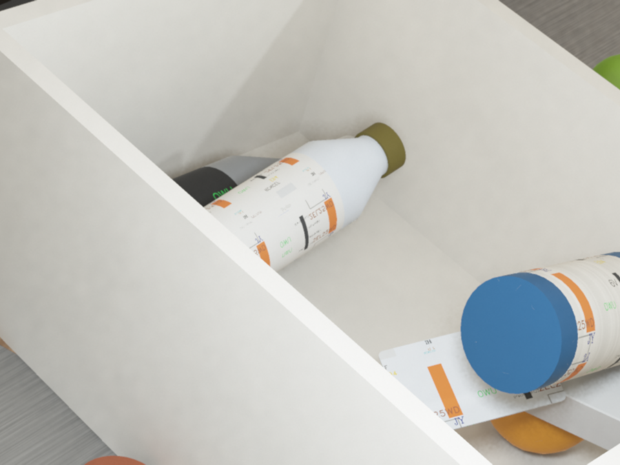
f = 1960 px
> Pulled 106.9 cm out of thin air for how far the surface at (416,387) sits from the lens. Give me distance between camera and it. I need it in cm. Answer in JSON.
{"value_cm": 101.4}
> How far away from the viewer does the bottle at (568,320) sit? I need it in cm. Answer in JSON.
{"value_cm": 93.4}
